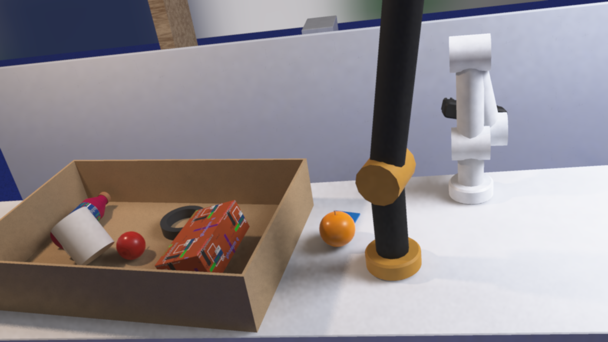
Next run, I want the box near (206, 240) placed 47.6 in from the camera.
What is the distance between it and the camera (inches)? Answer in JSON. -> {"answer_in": 41.8}
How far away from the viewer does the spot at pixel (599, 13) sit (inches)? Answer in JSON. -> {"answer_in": 56}
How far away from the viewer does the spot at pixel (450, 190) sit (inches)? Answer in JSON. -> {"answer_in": 48.8}
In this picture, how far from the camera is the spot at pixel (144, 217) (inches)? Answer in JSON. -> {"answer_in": 53.4}
